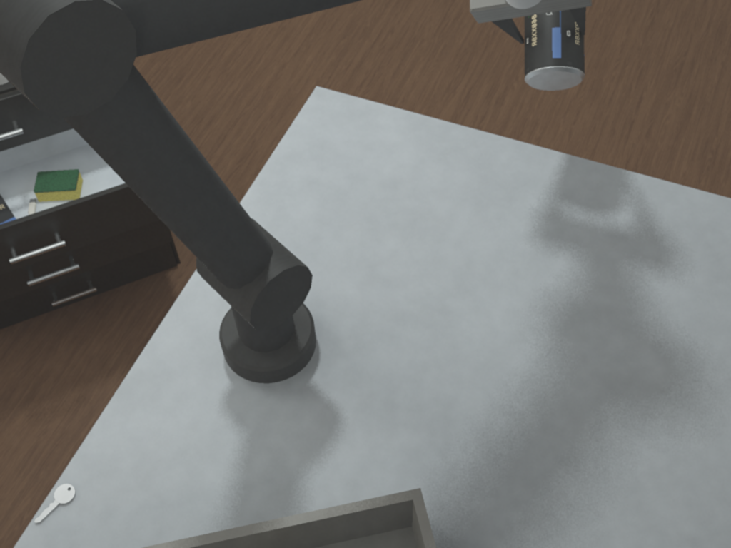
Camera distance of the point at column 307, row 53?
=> Roughly 2751 mm.
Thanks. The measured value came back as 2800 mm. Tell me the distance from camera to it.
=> 2800 mm.
